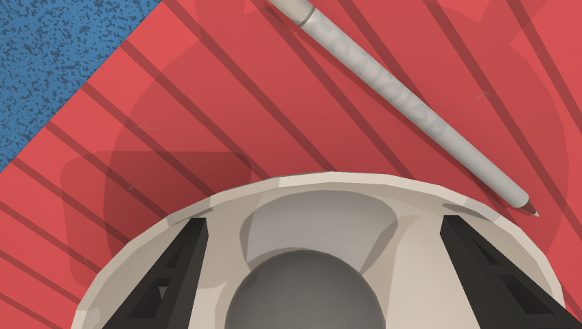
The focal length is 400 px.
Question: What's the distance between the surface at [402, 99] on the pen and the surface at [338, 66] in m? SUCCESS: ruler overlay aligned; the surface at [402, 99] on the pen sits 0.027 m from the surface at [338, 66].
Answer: 0.027

